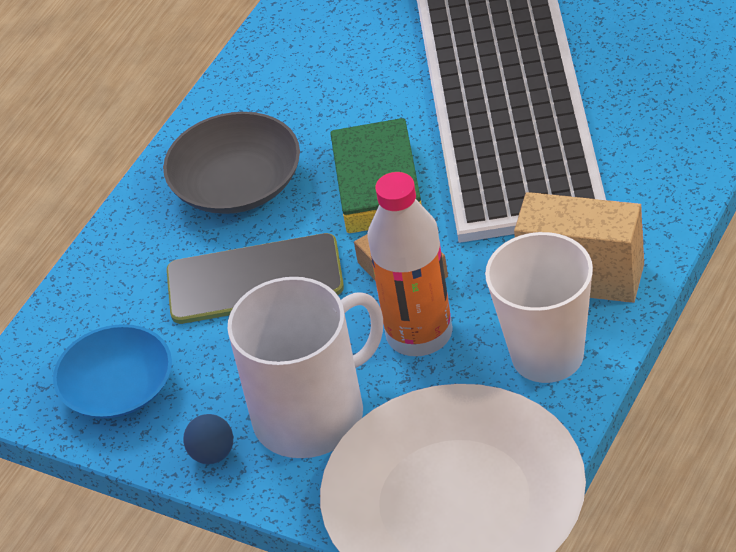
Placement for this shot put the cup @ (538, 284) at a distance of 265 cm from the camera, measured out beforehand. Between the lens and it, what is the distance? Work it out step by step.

Distance ≈ 265.0 cm (given)
Answer: 265.0 cm
